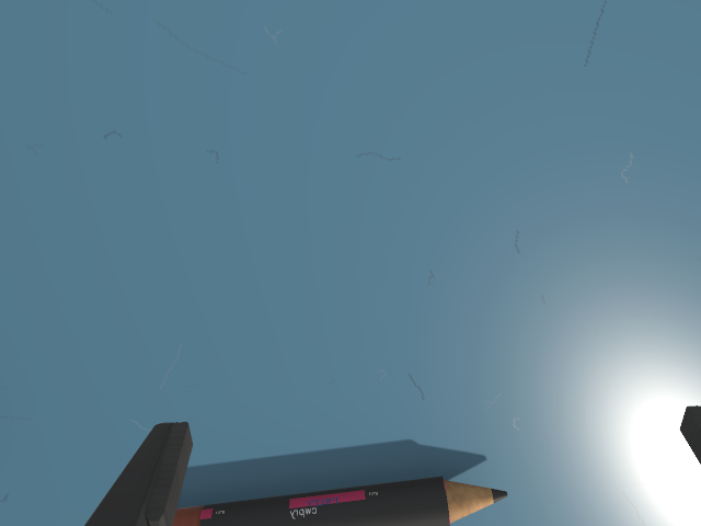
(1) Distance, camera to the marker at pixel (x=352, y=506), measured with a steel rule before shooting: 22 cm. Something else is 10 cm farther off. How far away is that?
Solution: 32 cm
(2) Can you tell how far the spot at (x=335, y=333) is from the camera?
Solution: Around 20.1 cm
